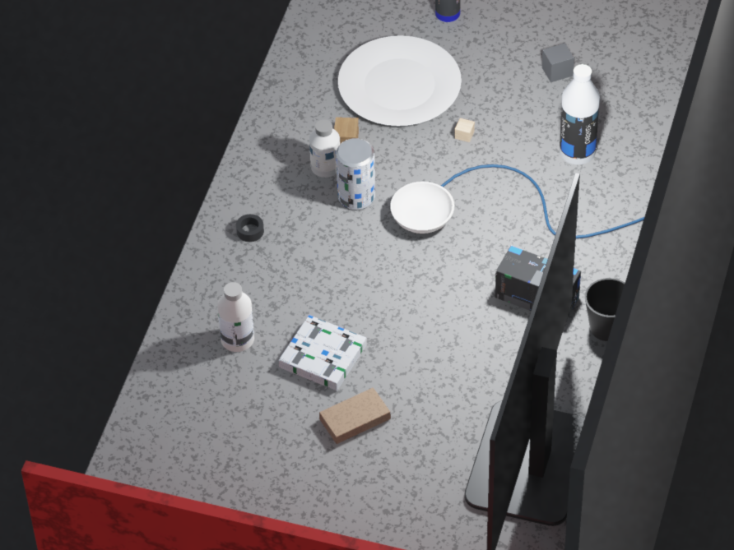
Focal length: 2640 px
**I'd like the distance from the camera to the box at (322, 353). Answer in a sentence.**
It's 14.5ft away.

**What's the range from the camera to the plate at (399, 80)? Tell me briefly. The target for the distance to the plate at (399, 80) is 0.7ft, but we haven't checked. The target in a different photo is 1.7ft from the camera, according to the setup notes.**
Roughly 15.8ft from the viewpoint.

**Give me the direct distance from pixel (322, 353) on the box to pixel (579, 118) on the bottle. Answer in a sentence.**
That's roughly 2.1ft.

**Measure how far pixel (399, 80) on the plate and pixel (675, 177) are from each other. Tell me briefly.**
Just about 3.1ft.

